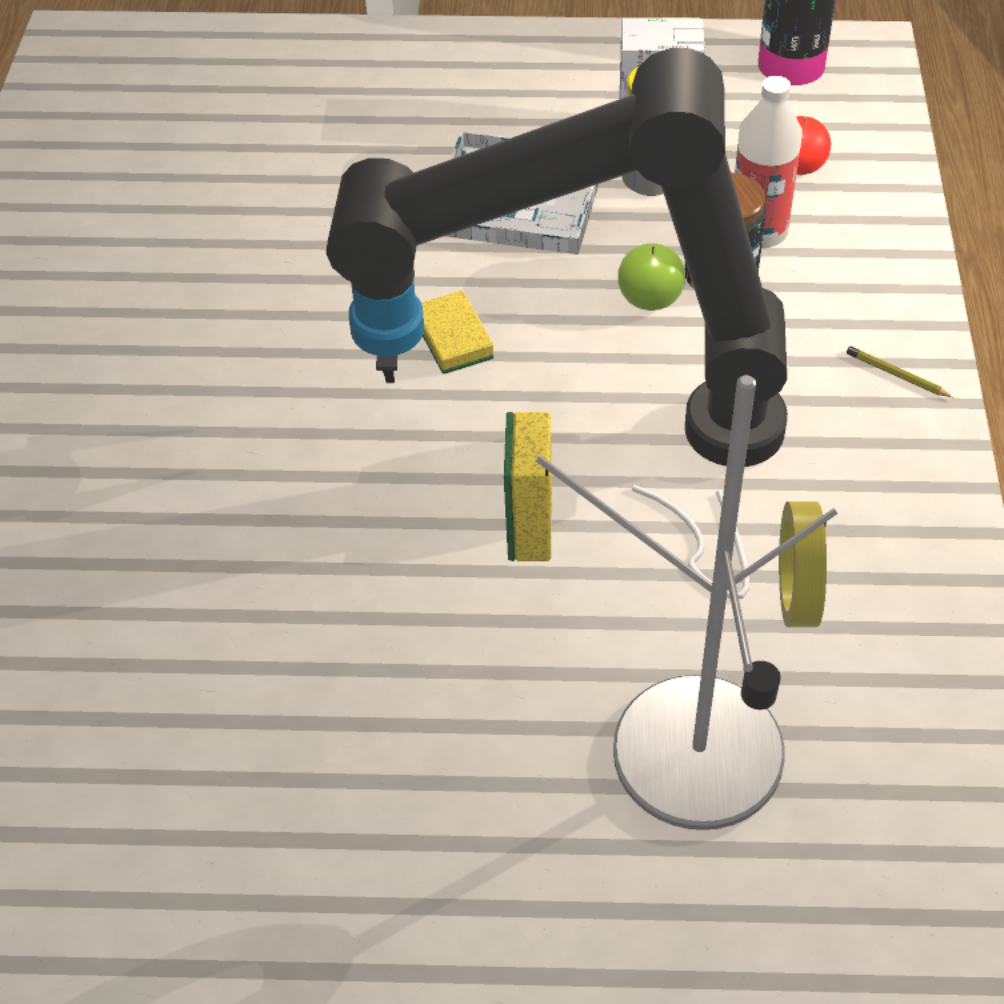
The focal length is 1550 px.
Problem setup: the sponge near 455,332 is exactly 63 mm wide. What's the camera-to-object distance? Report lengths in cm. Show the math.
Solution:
Actual span ≈ 6.3 cm (as stated)
Endpoints: (428, 344), (479, 319)
Span in pixels = √((479 − 428)² + (344 − 319)²) = 57 px
Distance from the camera = focal length × actual span ÷ span in pixels = 1550 × 6.3 ÷ 57 = 171.3 cm
